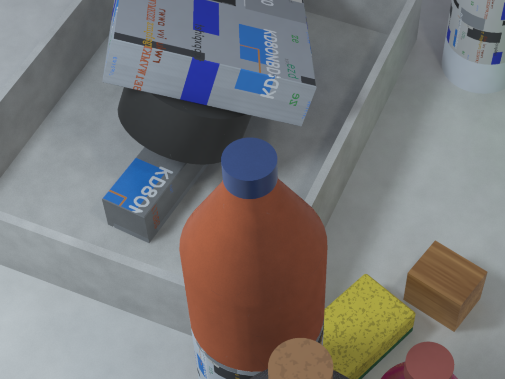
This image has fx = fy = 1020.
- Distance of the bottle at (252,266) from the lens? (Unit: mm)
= 568
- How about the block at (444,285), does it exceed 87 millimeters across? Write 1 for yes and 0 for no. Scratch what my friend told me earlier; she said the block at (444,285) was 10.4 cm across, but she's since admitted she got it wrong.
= 0
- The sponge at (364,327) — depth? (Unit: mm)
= 806
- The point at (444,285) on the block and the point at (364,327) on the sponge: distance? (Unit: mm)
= 72
